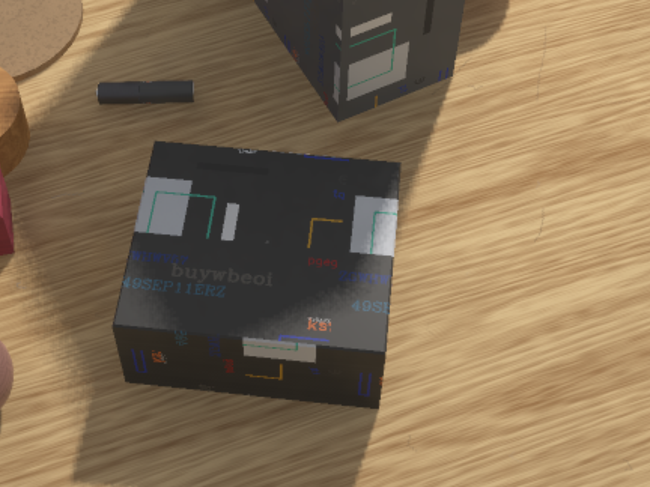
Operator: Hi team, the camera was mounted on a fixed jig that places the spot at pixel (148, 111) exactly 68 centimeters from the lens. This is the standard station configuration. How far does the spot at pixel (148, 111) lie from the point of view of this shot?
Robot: 68 centimeters from the camera.
